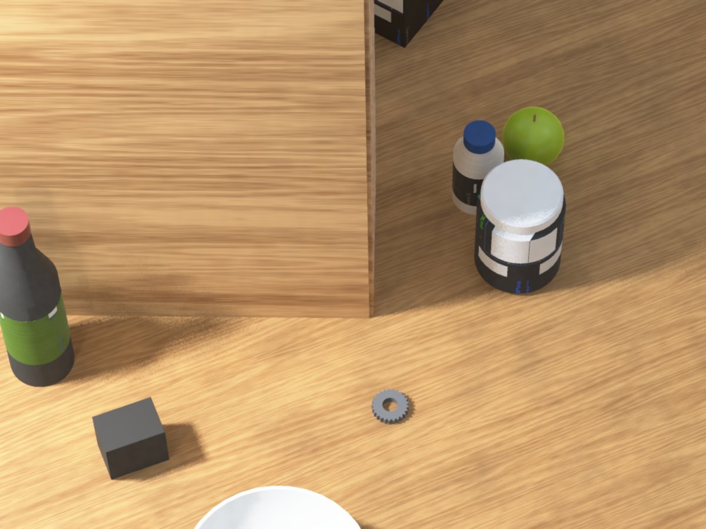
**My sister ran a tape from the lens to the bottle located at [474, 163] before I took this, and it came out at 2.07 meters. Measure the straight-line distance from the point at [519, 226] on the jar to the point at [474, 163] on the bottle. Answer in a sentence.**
I get 0.09 meters.

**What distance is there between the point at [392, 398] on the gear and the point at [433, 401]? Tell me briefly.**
Straight line: 0.03 meters.

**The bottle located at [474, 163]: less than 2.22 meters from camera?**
Yes.

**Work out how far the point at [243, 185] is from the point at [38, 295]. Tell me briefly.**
0.18 meters

